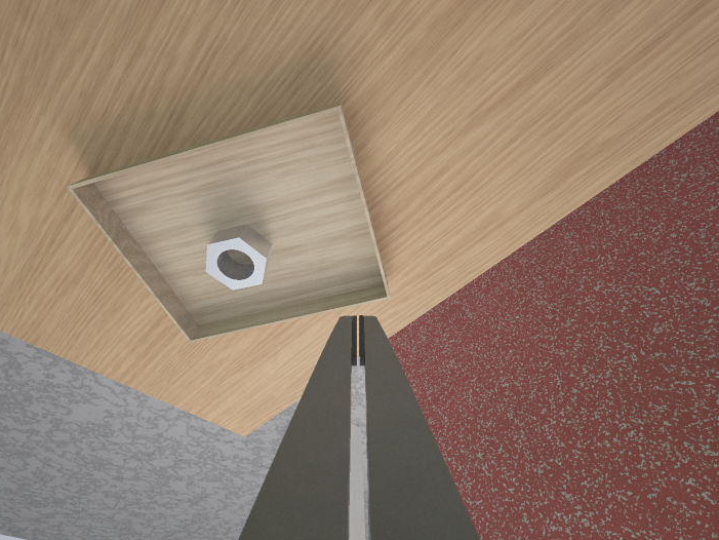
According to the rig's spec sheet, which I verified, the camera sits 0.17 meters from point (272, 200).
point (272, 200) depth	0.17 meters
